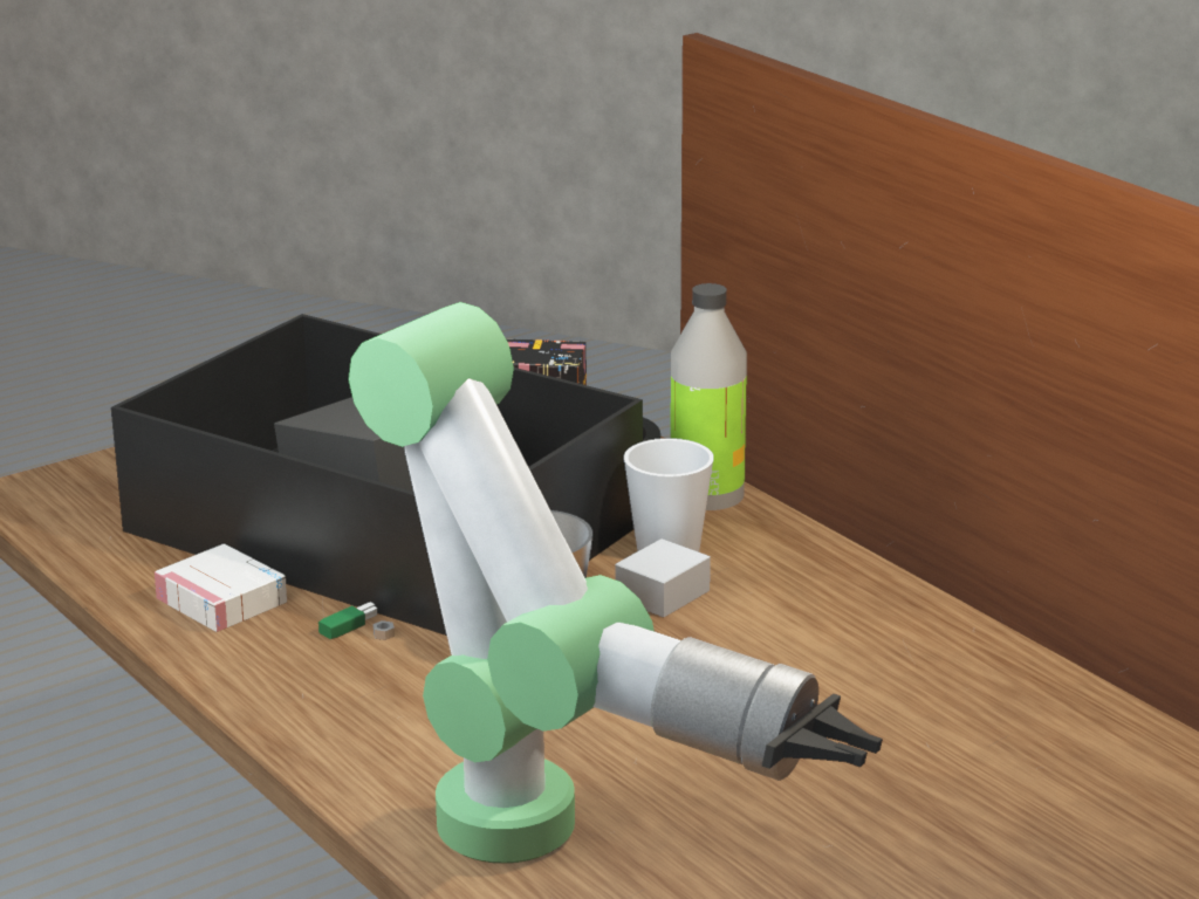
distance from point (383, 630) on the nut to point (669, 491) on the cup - 0.27 m
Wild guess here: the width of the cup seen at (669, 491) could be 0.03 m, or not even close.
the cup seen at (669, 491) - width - 0.06 m
